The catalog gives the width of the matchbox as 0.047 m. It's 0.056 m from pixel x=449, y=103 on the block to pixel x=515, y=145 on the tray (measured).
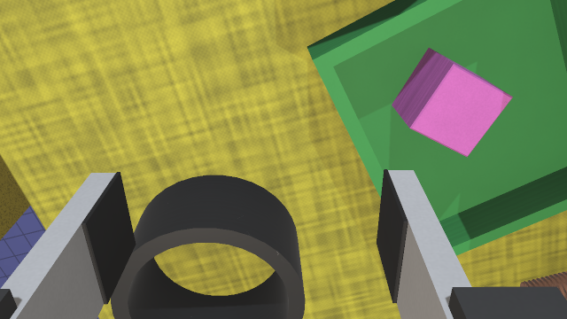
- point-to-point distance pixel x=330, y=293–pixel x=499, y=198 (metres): 0.09
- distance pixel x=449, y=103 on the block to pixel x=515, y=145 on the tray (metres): 0.056
